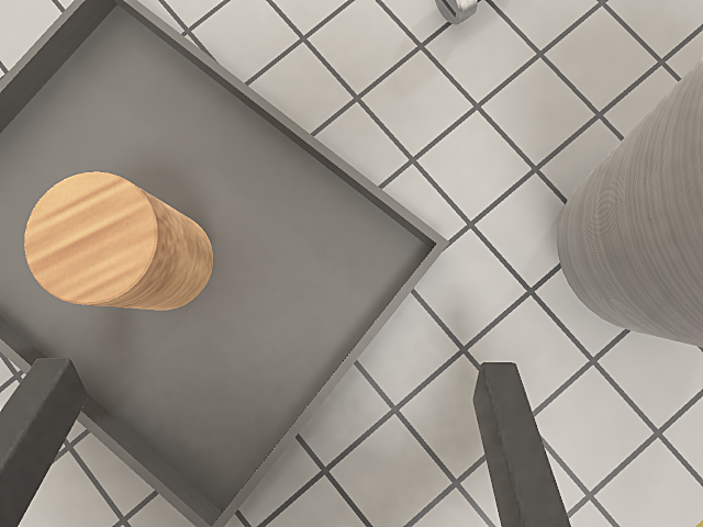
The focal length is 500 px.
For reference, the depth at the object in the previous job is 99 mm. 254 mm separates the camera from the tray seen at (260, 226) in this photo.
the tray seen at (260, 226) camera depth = 254 mm
